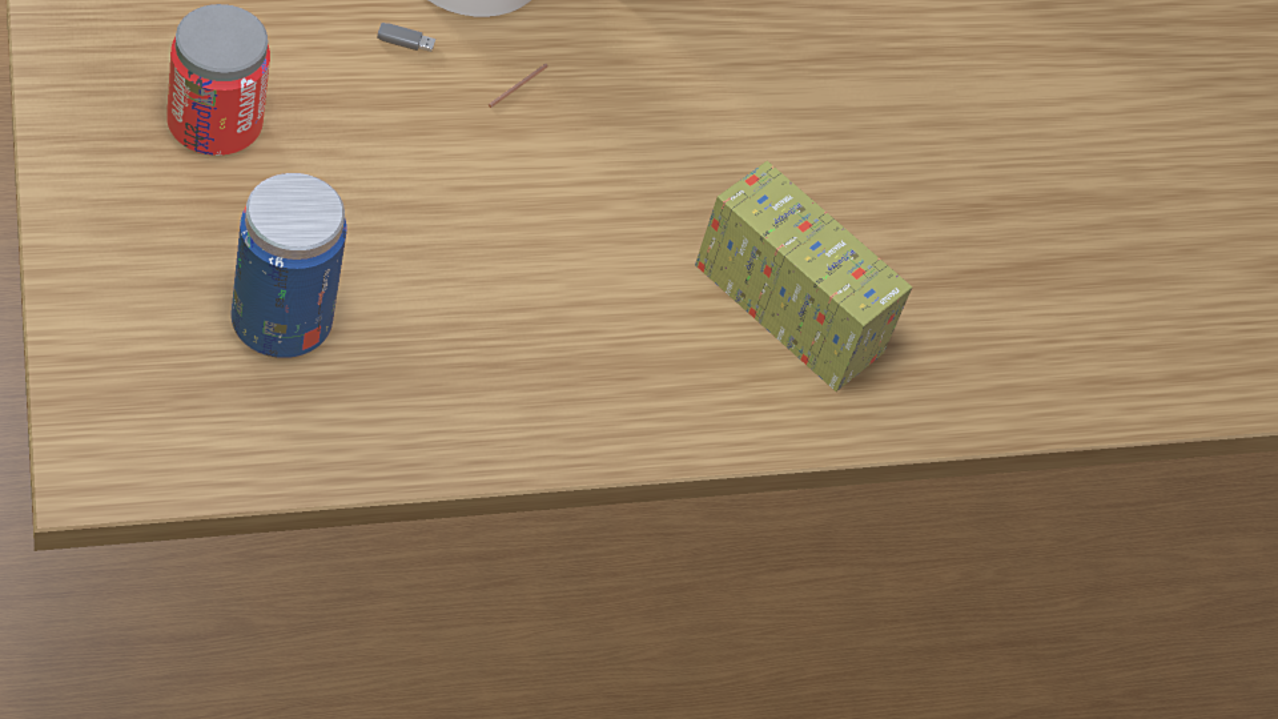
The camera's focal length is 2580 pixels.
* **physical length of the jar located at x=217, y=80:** 12 cm
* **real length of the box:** 18 cm
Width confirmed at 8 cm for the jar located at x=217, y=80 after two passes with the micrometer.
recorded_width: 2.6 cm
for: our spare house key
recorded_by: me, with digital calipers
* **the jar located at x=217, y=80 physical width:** 8 cm
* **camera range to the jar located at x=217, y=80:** 212 cm
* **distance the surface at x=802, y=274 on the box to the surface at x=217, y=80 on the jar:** 51 cm
